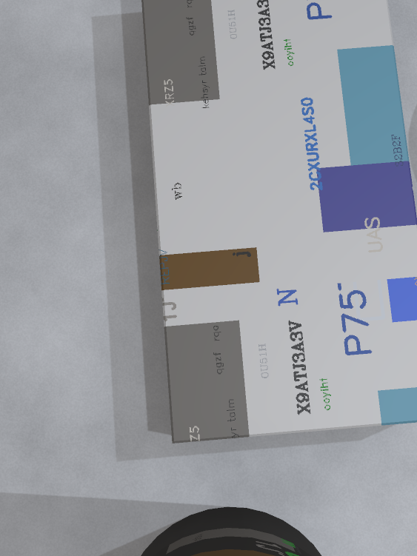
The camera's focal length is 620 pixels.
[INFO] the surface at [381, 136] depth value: 23.2 centimetres
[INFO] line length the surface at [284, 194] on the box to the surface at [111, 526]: 14.7 centimetres
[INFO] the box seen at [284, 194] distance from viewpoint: 22.9 centimetres
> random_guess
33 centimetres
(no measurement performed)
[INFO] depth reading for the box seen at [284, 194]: 22.9 centimetres
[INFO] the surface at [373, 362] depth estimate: 21.7 centimetres
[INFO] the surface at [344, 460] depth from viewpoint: 24.6 centimetres
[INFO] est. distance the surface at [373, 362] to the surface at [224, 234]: 7.1 centimetres
